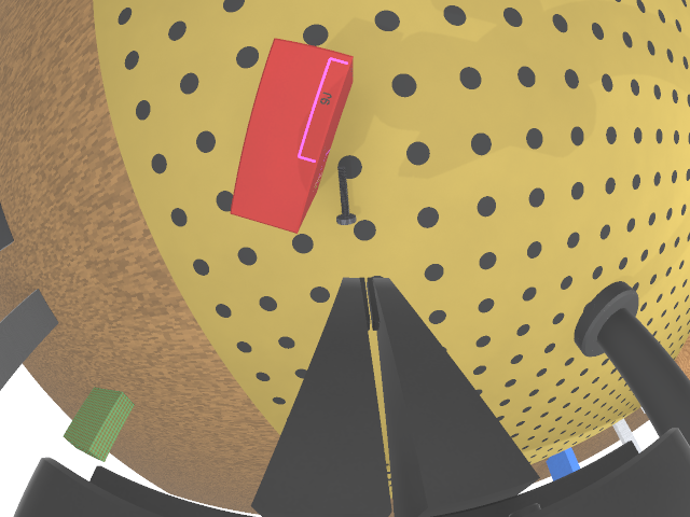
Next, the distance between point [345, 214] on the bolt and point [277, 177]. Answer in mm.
74 mm
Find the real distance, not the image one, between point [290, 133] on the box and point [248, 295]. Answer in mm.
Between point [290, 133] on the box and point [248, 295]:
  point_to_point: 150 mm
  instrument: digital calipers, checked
150 mm
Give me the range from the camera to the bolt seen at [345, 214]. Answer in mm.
171 mm
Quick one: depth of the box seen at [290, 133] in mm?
93 mm
